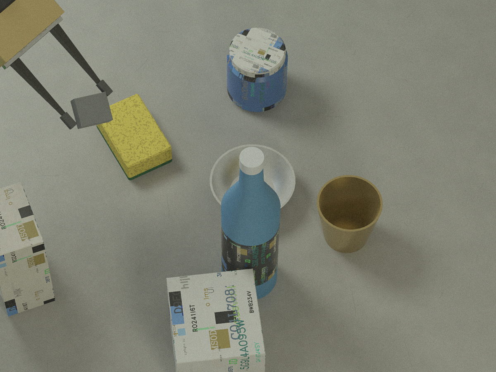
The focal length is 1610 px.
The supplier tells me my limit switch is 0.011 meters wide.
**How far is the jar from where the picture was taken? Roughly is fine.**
2.3 meters.

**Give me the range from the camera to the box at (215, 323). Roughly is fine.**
2.1 meters.

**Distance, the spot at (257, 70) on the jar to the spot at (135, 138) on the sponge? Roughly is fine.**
0.2 meters.

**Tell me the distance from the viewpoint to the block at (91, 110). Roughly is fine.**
2 meters.

